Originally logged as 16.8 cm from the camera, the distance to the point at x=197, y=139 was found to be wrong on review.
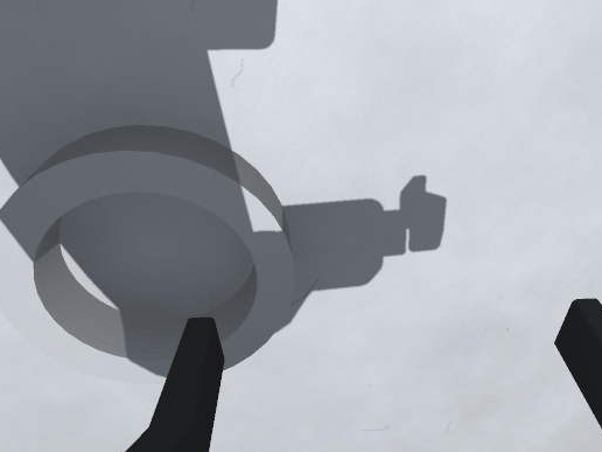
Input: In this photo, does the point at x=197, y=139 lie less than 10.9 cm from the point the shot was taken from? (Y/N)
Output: N
